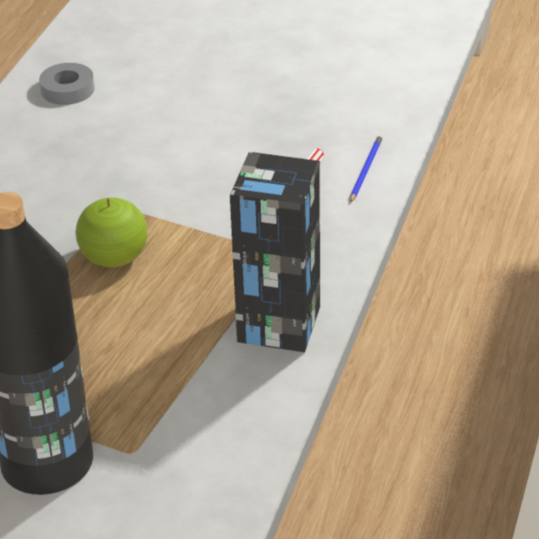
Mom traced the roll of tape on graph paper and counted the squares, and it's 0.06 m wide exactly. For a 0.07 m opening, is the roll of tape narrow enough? yep
